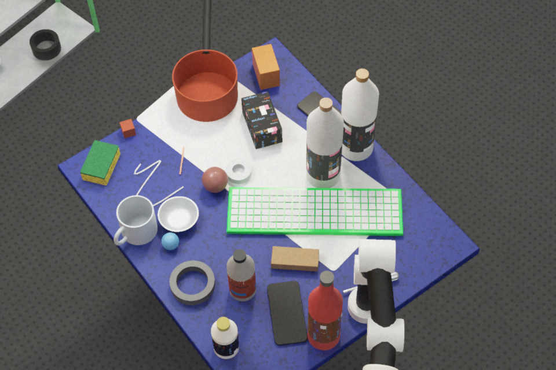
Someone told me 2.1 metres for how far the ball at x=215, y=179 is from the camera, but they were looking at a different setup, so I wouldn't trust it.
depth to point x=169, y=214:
2.7 metres
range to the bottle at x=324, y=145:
2.6 metres
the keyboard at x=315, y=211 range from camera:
2.7 metres
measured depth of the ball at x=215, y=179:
2.7 metres
